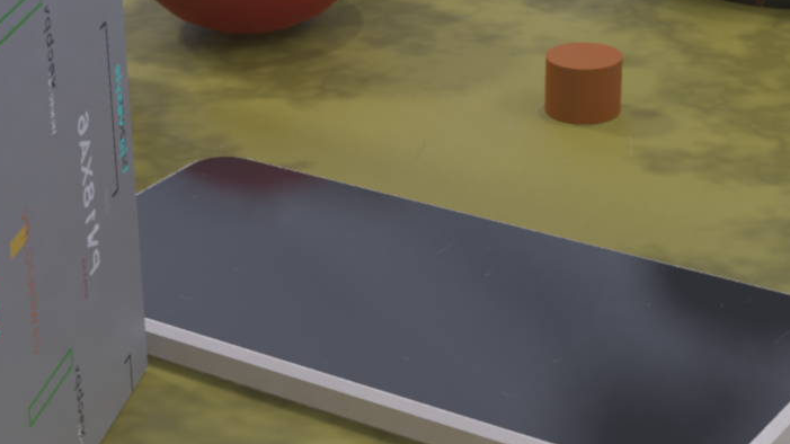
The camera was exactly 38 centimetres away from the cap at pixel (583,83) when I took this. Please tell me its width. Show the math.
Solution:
Distance = 38.0 cm (as stated)
Edges: (546, 82), (621, 85)
Size in pixels = sqrt((621 - 546)^2 + (85 - 82)^2) = 75 px
Focal length ≈ 2160 px
Real size = distance * size in pixels / focal length = 38.0 * 75 / 2160 = 1.3 cm
